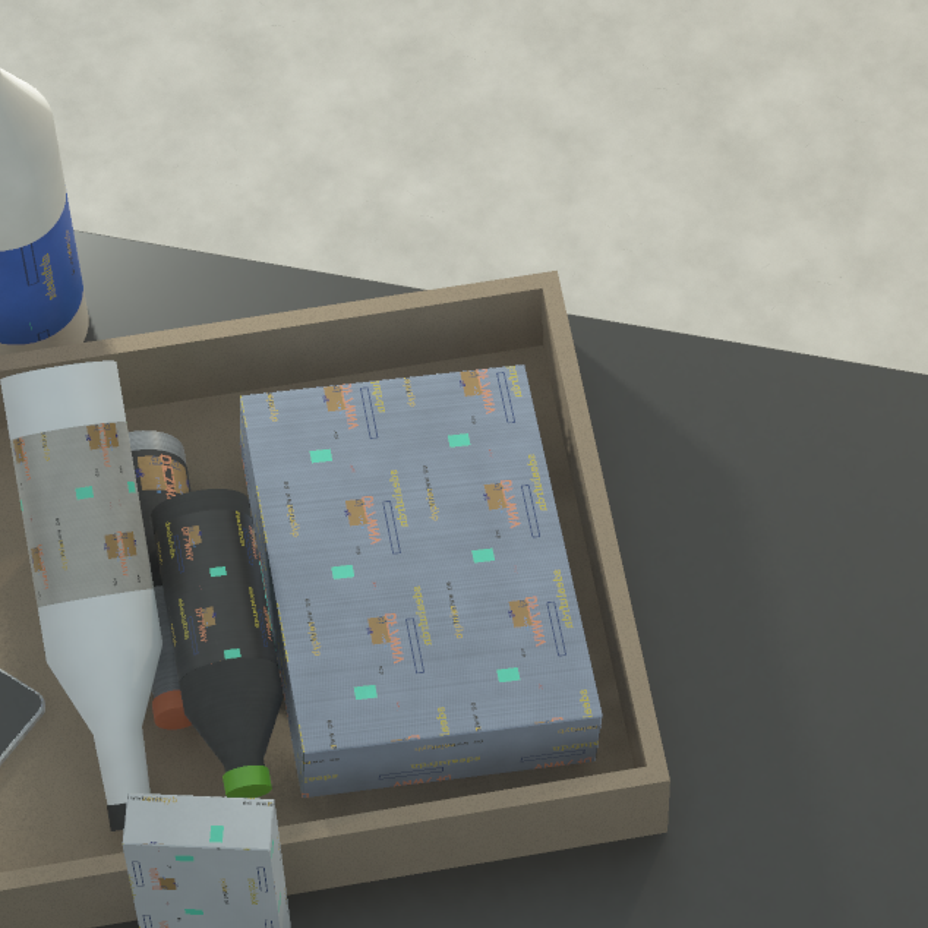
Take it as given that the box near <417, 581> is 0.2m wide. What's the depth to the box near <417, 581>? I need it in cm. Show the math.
Real span: about 20.0 cm (as stated)
Edges: (269, 604), (566, 552)
Span in the image = sqrt((566 - 269)^2 + (604 - 552)^2) = 302 px
Focal length: about 4160 px
Distance = focal length * real span / span in the image = 4160 * 20.0 / 302 = 275.5 cm
